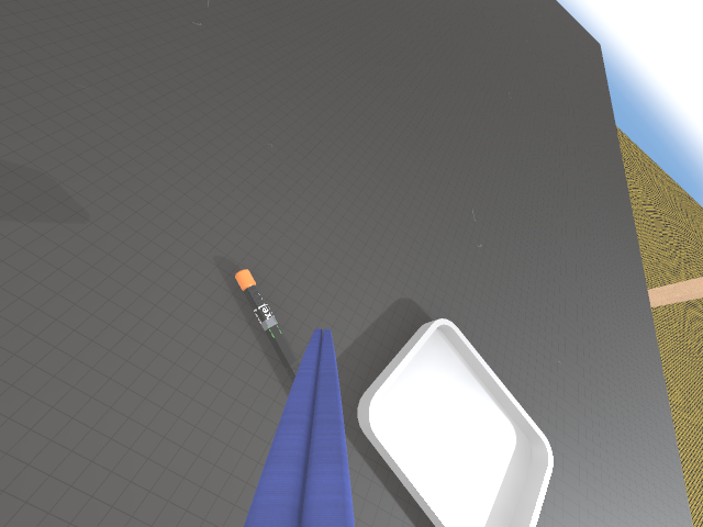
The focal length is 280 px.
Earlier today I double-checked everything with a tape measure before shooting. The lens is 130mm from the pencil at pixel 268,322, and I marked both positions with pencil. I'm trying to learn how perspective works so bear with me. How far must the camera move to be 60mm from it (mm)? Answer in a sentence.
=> Going by the figure you gave, it's 70mm.
